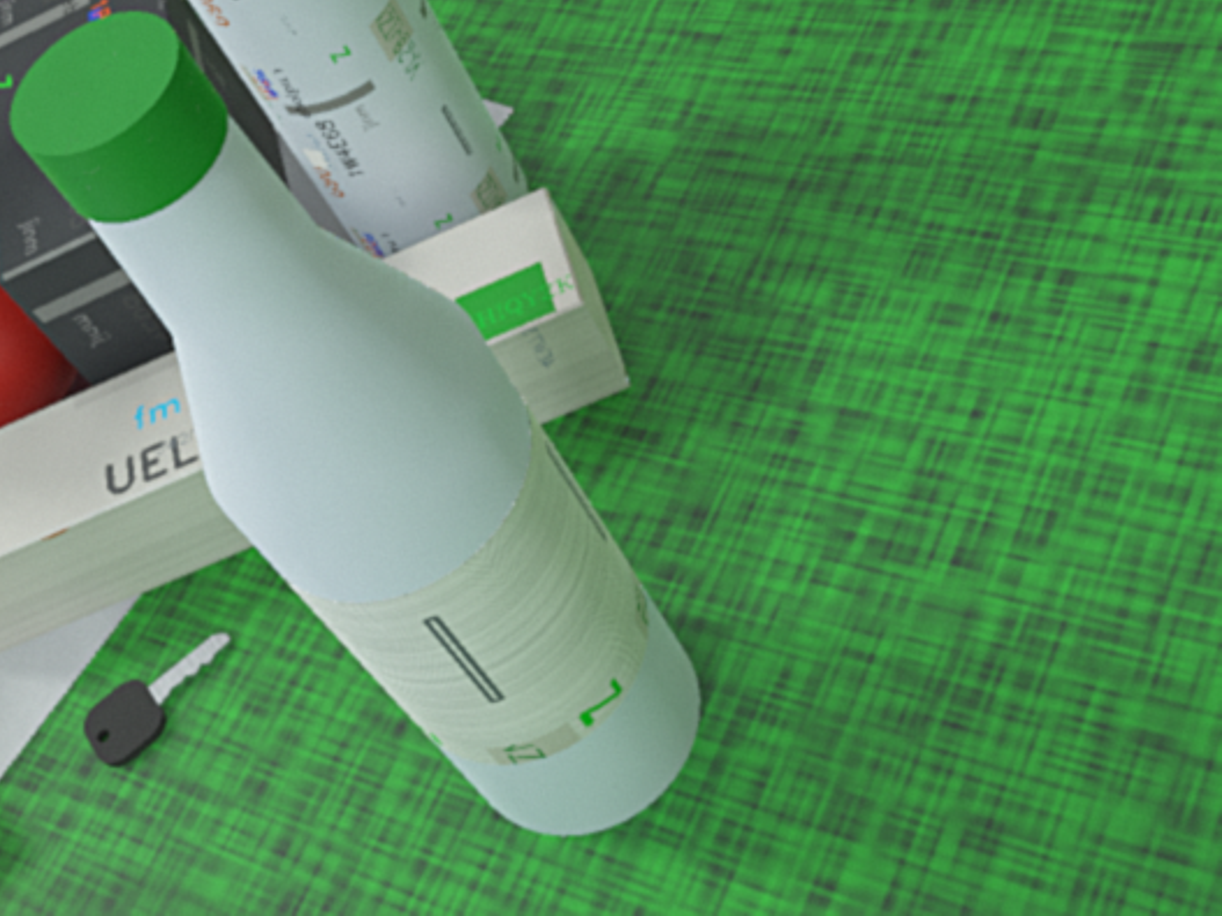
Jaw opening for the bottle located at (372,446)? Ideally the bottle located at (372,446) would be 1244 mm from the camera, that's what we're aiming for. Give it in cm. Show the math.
Depth ≈ 37.1 cm
Edges: (239, 525), (469, 319)
Apparent size = sqrt((469 - 239)^2 + (525 - 319)^2) = 309 px
Focal length ≈ 1980 px
True size = depth * apparent size / focal length = 37.1 * 309 / 1980 = 5.8 cm
